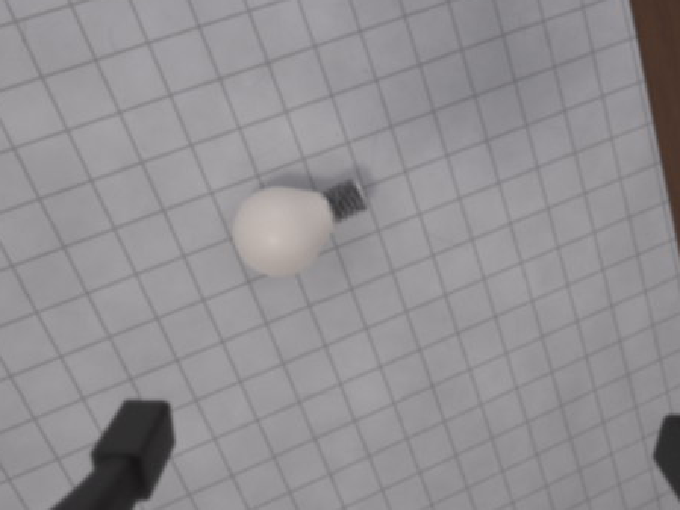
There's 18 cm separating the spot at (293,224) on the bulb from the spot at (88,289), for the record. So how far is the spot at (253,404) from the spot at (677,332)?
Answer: 44.1 cm
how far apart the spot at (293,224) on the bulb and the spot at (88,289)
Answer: 18 cm
